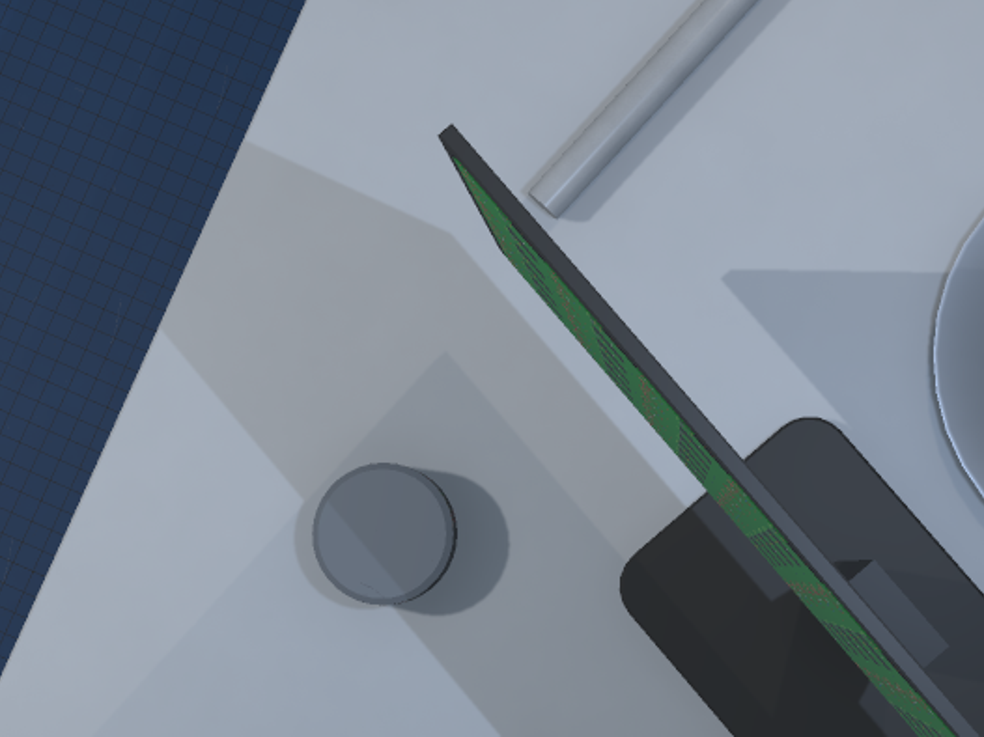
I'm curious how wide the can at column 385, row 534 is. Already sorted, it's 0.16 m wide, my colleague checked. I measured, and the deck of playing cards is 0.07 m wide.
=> 0.16 m
